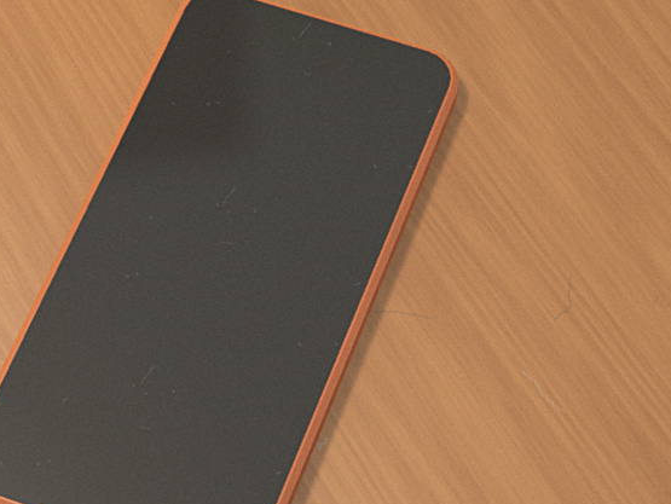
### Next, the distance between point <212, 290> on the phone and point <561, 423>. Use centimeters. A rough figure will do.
9

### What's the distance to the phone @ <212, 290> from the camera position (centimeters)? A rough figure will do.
56

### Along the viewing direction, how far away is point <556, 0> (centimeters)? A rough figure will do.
61

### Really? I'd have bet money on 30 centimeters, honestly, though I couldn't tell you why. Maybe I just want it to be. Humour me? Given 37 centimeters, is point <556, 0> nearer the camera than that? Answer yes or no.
No

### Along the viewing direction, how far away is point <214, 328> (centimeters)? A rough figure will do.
55

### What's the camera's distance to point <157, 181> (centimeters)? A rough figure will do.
57

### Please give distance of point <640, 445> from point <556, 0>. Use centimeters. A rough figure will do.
13

